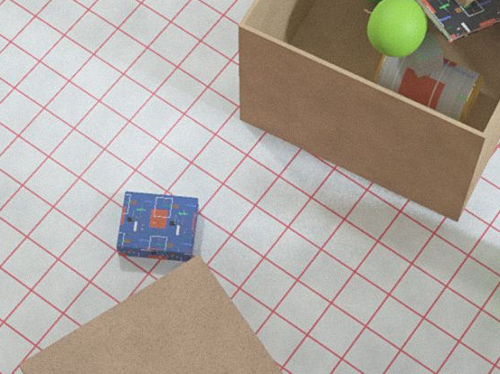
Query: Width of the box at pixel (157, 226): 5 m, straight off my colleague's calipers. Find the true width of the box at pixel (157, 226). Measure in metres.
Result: Roughly 0.09 m. The 5 m figure must have the wrong number or unit.
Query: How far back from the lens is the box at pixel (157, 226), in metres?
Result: 1.59 m.
